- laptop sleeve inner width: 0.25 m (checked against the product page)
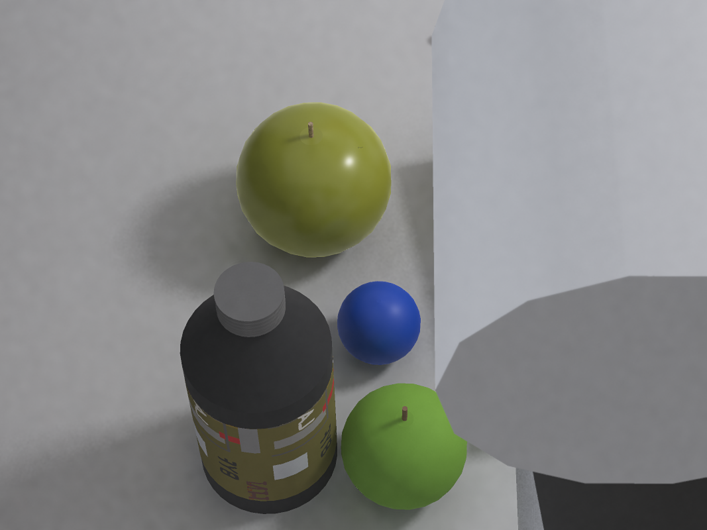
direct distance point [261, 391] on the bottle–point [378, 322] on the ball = 0.12 m
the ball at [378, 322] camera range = 0.82 m
